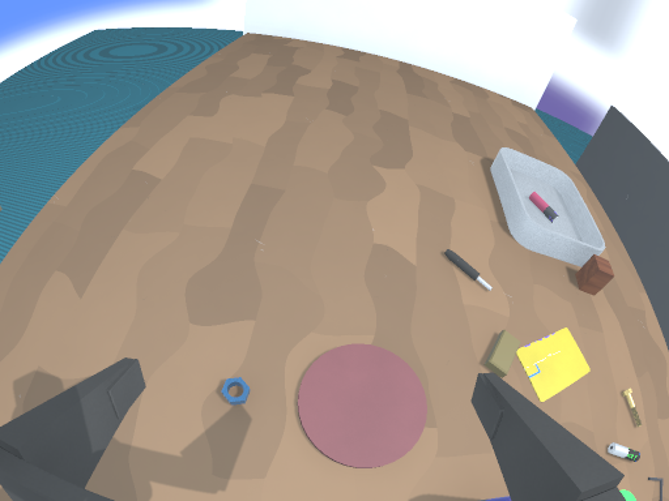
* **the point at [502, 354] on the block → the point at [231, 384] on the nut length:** 20.8 centimeters
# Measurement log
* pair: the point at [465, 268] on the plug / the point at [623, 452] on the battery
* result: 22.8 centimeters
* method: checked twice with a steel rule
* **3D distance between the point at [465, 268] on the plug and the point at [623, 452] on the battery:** 22.8 centimeters
